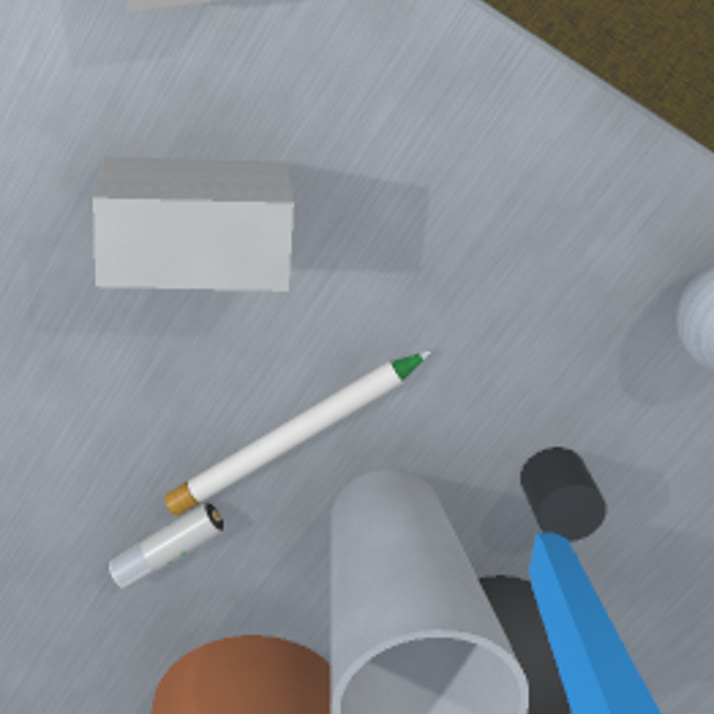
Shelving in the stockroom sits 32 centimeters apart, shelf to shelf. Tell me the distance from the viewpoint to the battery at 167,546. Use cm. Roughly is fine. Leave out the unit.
44
